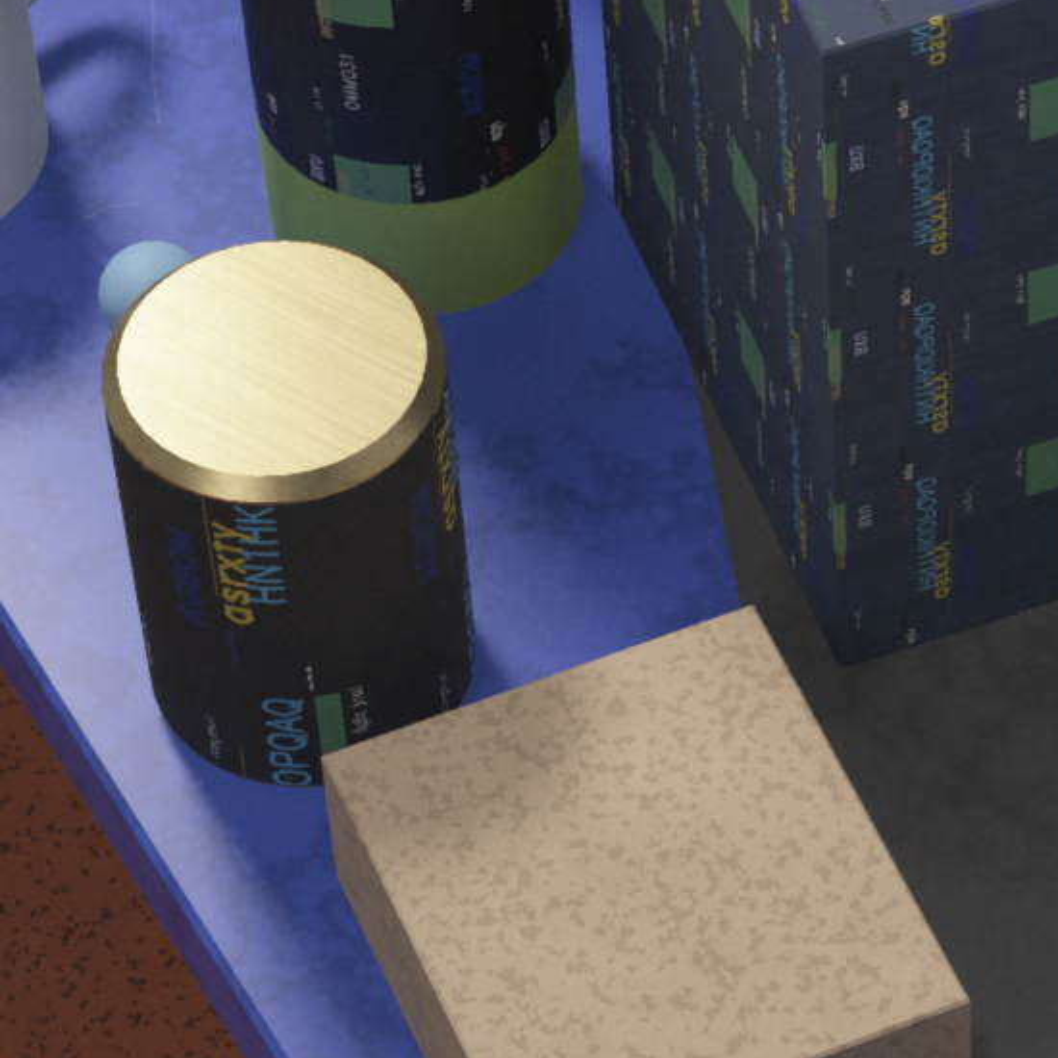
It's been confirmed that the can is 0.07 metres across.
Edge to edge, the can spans 0.07 metres.
